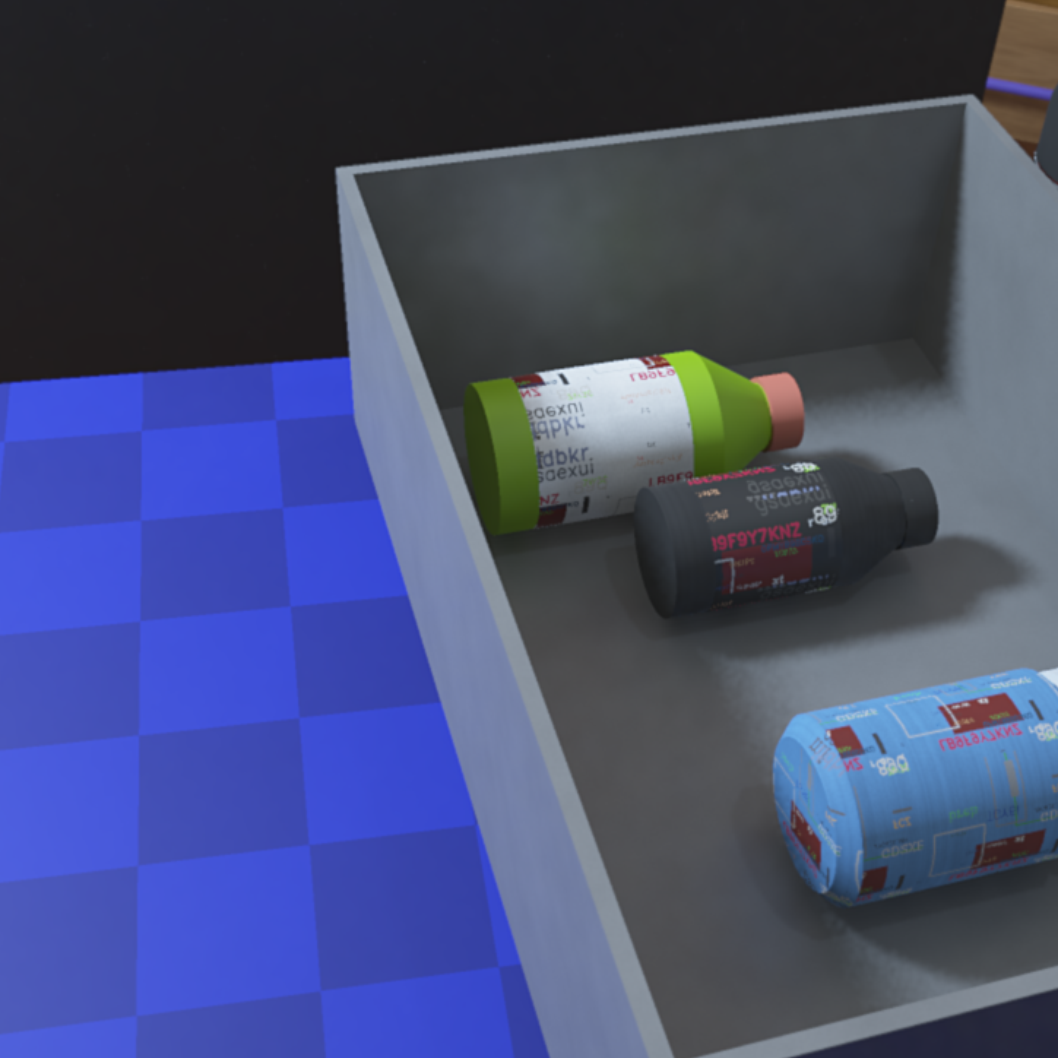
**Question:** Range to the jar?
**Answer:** 0.49 m

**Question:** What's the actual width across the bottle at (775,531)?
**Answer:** 0.048 m

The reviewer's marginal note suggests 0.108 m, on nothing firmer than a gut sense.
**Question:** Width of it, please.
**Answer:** 0.048 m

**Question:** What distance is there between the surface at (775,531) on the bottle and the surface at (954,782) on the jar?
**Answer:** 0.13 m

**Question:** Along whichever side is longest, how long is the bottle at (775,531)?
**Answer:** 0.114 m

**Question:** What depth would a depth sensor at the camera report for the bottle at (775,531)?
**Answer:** 0.584 m

